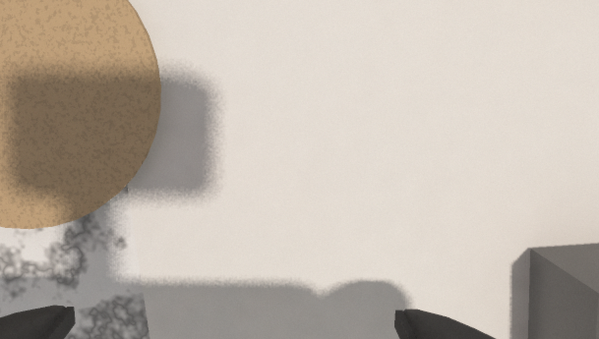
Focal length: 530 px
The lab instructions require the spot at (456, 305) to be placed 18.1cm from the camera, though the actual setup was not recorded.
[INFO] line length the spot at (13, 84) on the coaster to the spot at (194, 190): 6.3cm
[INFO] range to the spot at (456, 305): 18.2cm
